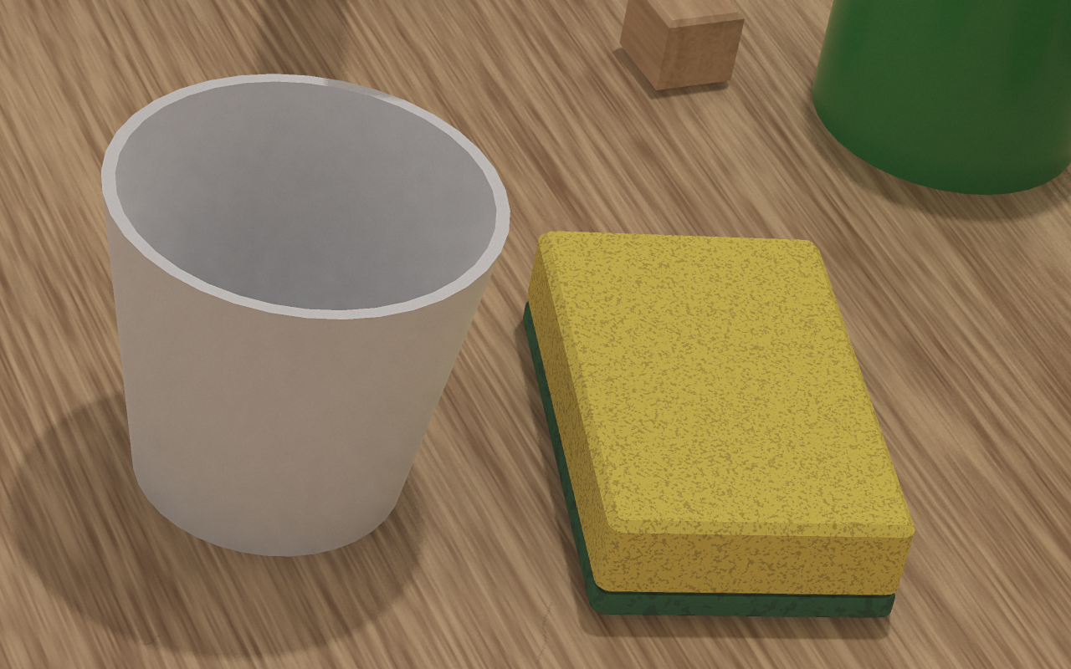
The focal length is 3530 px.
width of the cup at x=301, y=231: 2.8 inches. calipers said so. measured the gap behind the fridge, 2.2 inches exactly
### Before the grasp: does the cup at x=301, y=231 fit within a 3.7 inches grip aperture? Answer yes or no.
yes

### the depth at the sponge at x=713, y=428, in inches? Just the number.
27.8

